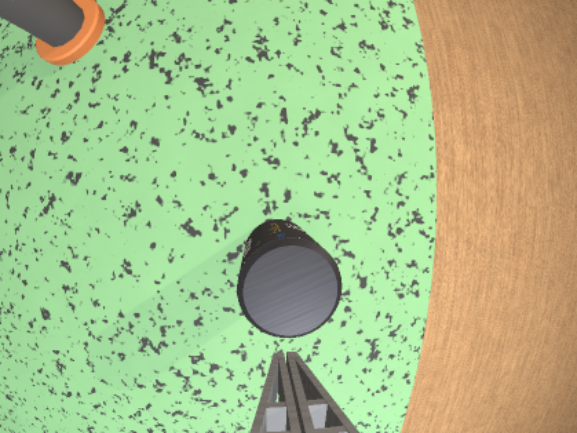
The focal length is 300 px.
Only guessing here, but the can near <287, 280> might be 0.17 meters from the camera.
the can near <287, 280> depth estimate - 0.18 meters
